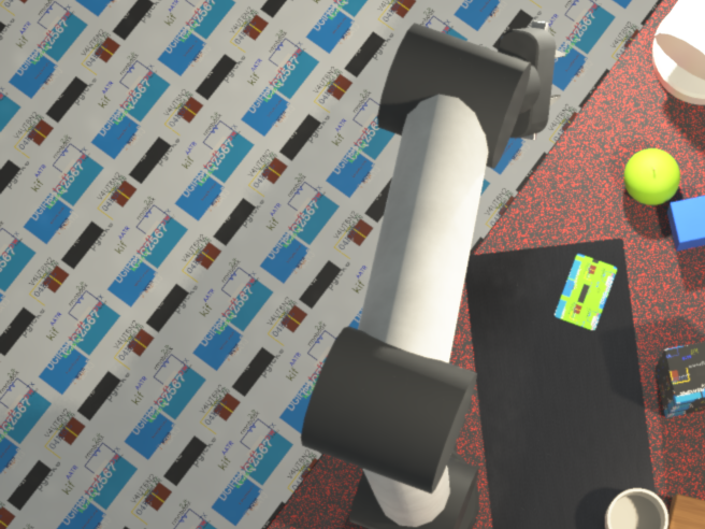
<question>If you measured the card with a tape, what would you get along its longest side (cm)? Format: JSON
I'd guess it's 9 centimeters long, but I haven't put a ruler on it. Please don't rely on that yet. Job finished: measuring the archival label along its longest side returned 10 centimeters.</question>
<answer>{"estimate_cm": 8}</answer>
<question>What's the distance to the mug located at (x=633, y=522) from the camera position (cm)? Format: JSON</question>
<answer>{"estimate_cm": 209}</answer>
